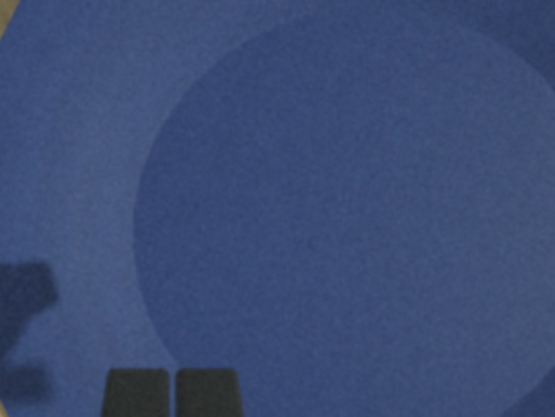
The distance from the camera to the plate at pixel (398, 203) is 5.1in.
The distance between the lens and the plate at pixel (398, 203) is 5.1in.
